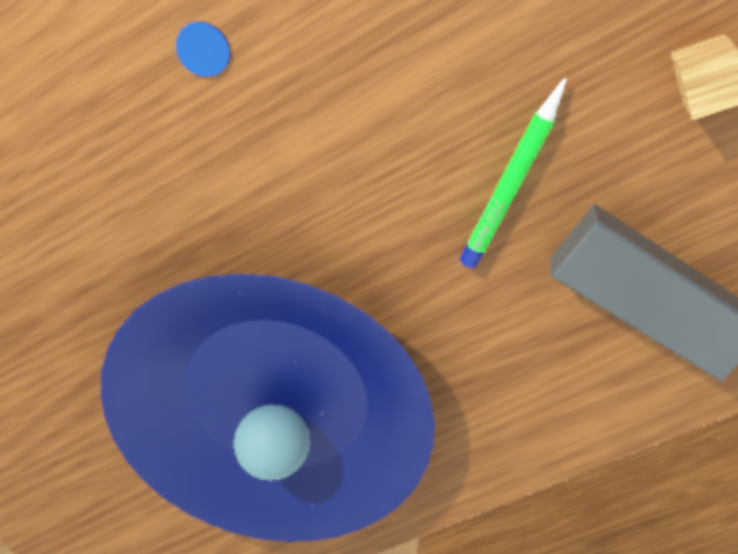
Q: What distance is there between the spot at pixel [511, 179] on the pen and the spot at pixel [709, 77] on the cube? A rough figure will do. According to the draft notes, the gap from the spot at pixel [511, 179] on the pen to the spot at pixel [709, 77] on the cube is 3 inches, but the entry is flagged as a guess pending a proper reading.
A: Around 4 inches.
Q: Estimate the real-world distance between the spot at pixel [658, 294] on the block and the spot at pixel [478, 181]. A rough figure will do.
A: Somewhere around 4 inches.
